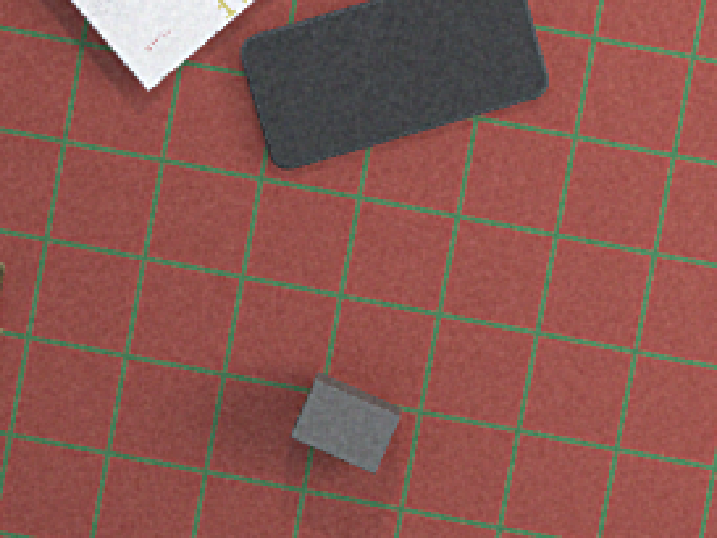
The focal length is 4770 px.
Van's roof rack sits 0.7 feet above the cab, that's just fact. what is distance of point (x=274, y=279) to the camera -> 7.9 feet.
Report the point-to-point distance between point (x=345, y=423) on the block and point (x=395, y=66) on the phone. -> 0.6 feet.
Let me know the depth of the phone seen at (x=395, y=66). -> 7.8 feet.
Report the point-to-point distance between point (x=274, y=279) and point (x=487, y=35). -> 0.5 feet.
